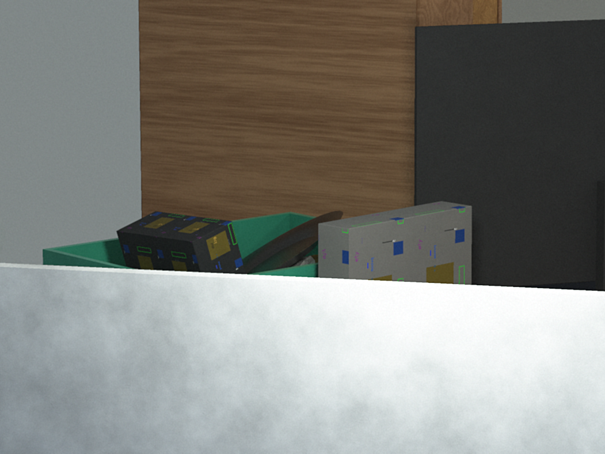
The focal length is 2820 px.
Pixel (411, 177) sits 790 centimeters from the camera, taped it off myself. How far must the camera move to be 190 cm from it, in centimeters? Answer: 600 cm
